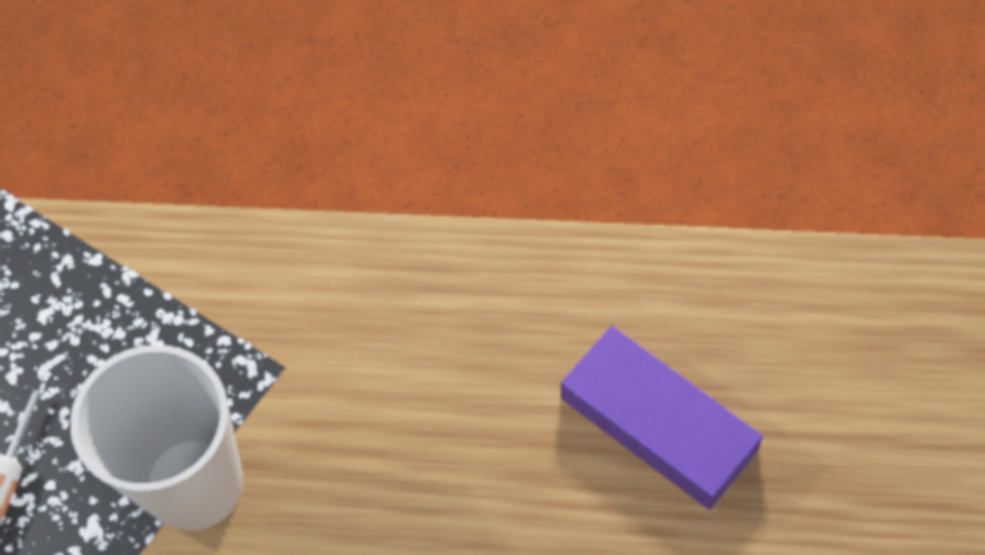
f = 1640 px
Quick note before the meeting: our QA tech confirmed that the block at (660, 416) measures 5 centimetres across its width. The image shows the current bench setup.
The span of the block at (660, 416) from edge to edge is 5 centimetres.
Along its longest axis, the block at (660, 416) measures 11 centimetres.
